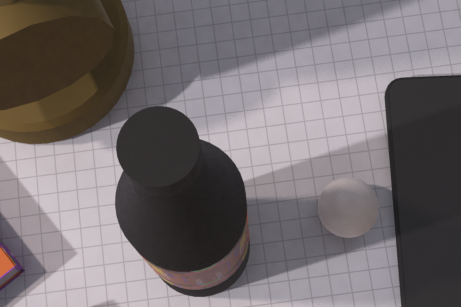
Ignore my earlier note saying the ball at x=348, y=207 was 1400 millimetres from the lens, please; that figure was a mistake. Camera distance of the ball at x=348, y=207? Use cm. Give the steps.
Real size ≈ 3.5 cm
Endpoints: (318, 207), (378, 207)
Apparent size = 378 − 318 = 60 px
Focal length ≈ 910 px
Distance from the camera = focal length × real size / apparent size = 910 × 3.5 / 60 = 53.1 cm
